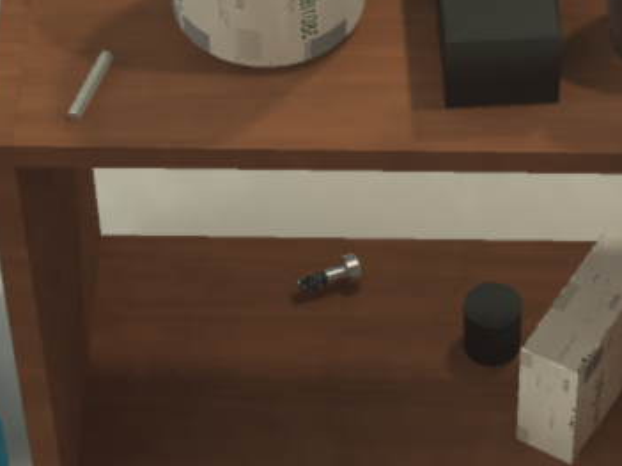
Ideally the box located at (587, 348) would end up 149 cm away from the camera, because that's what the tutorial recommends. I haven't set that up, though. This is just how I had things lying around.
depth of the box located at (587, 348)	139 cm
